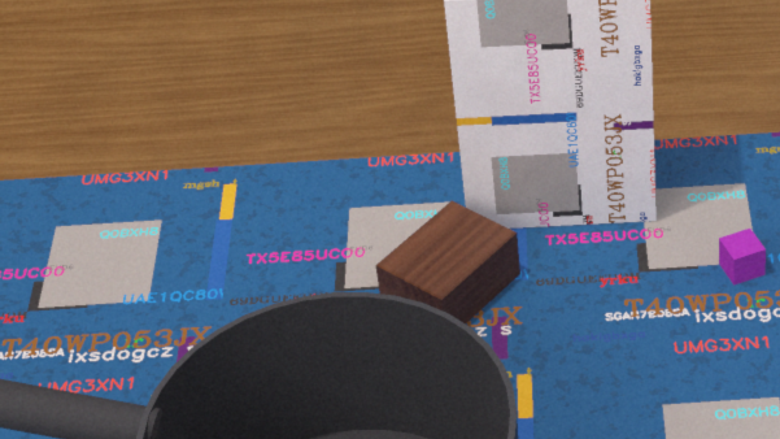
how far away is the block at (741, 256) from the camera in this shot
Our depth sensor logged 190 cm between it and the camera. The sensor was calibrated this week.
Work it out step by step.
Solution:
Depth: about 190.0 cm (as stated)
Answer: 190.0 cm
